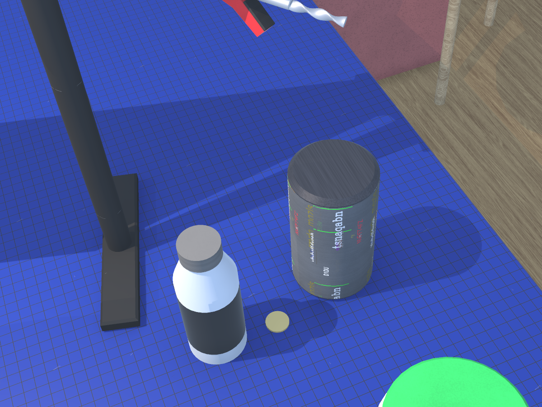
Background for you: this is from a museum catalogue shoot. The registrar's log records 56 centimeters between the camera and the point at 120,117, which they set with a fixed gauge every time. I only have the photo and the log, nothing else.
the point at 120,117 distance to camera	56 centimeters.
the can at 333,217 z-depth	38.7 centimeters.
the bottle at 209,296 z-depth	37.5 centimeters.
